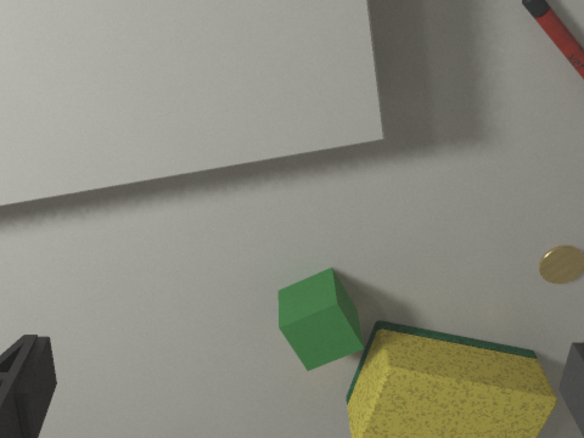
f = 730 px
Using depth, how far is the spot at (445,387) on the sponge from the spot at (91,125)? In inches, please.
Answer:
7.9 in
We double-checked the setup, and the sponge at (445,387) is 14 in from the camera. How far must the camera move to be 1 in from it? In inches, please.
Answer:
13 in
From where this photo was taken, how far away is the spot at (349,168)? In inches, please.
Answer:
13.3 in
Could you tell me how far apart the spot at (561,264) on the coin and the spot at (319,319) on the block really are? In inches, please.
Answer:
4.9 in
